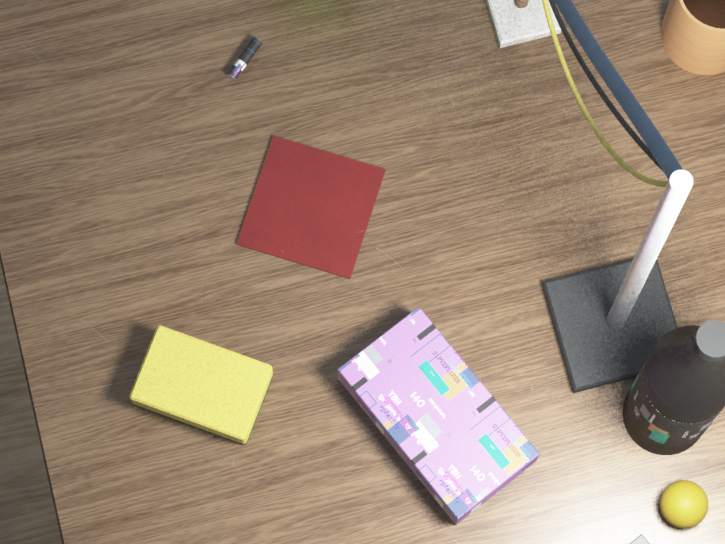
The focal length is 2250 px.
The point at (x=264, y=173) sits 6.8 ft from the camera.
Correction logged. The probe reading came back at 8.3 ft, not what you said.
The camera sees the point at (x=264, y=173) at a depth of 8.3 ft.
